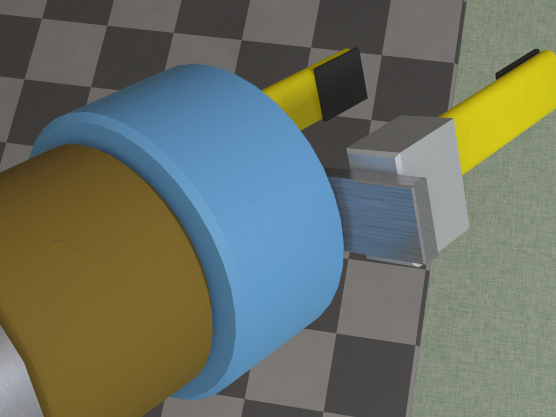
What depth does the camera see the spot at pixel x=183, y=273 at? 22.8 cm
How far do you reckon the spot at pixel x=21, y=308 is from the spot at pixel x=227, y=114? 7 cm
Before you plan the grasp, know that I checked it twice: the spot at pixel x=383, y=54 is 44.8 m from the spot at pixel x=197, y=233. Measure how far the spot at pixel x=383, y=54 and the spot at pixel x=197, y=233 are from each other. 44.8 m can't be right. It looks like about 44.8 cm.
